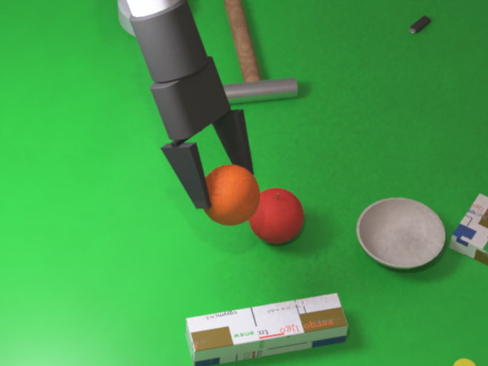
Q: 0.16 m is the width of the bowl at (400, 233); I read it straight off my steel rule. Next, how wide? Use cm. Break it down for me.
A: Physical size = 16.0 cm (as stated)
No estimate is needed, so the answer is 16.0 cm.
